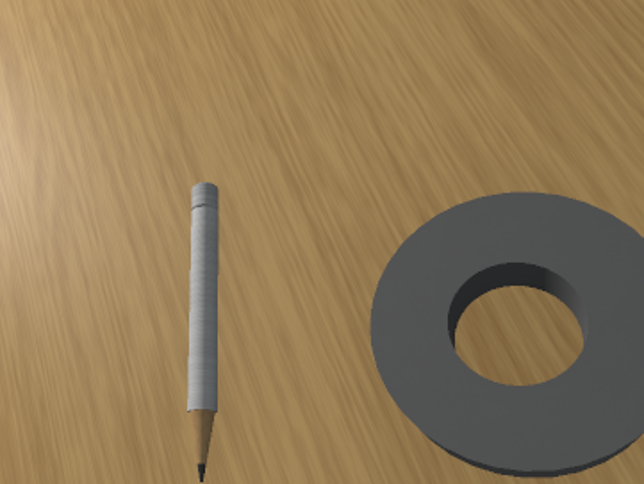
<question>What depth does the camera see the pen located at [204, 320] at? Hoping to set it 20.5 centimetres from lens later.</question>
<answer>about 21.8 centimetres</answer>
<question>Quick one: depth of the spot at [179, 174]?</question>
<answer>about 25.4 centimetres</answer>
